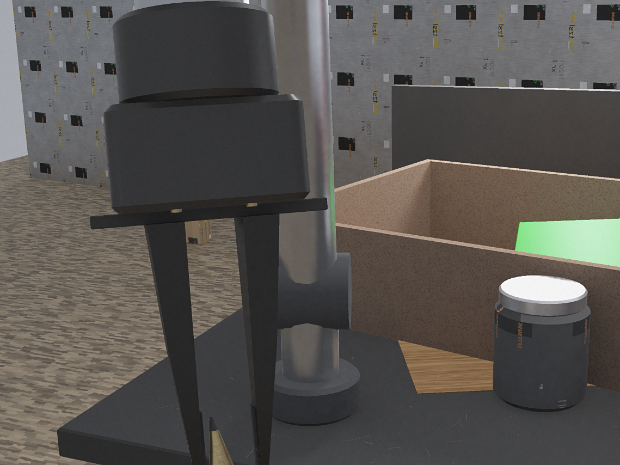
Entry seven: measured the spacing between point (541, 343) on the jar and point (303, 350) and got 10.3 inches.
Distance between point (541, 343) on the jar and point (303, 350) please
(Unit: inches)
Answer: From point (541, 343) on the jar to point (303, 350) it is 10.3 inches.
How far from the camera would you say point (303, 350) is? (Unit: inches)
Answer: The camera is separated from point (303, 350) by 42.3 inches.
